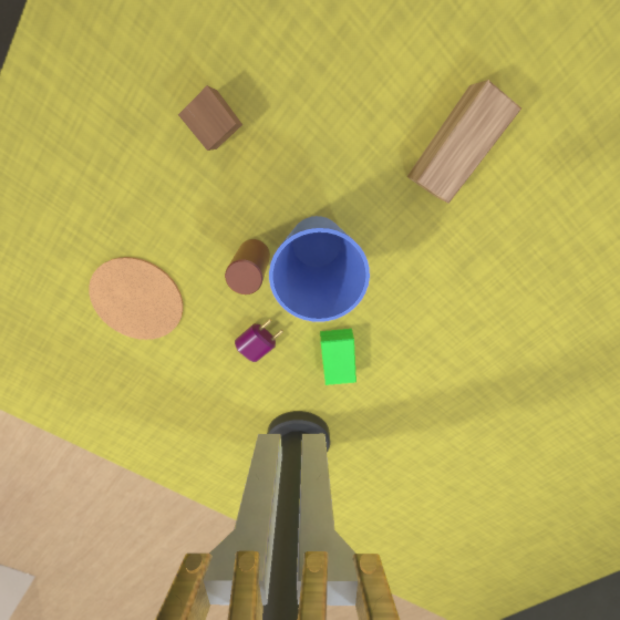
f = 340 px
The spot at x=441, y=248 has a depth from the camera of 0.36 m.
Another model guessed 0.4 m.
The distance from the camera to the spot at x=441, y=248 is 0.36 m.
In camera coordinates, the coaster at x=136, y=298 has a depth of 0.38 m.
